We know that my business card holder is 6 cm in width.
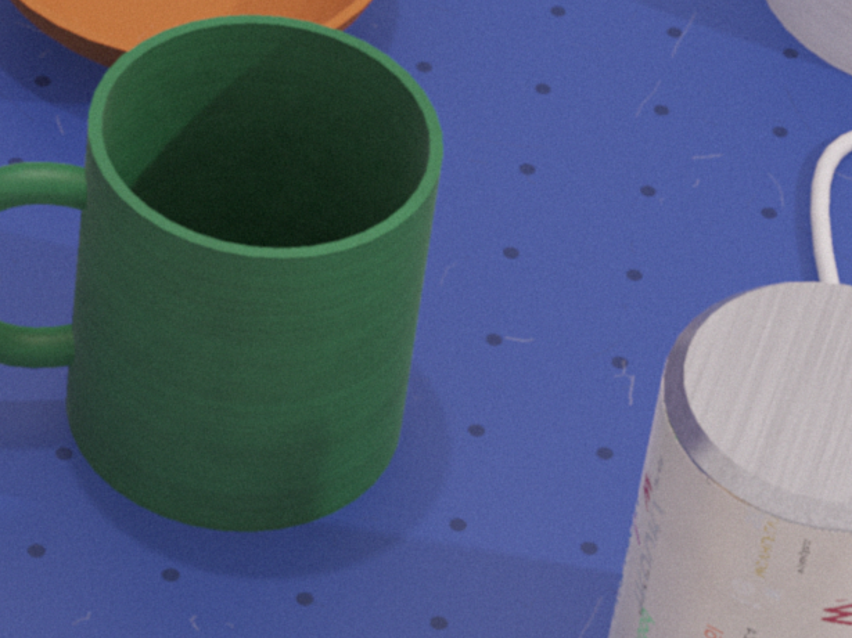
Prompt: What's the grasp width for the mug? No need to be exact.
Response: 12 cm

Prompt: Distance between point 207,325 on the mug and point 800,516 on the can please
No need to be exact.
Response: 15 cm

